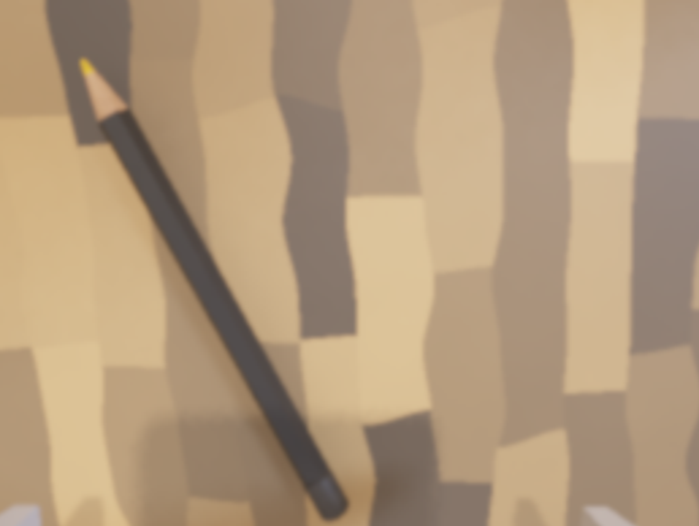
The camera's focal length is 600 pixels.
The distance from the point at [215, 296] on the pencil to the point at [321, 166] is 4 cm.
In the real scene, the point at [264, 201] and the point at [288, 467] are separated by 7 cm, point to point.
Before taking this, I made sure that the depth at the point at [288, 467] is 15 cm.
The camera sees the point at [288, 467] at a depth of 15 cm.
